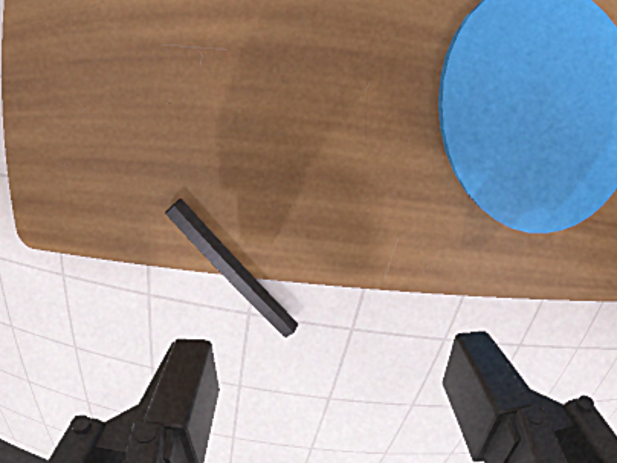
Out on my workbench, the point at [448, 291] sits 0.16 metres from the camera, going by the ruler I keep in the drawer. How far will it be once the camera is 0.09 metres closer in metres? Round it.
0.07 metres

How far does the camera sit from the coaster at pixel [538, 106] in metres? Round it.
Roughly 0.12 metres

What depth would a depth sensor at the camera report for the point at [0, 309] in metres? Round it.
Roughly 0.17 metres

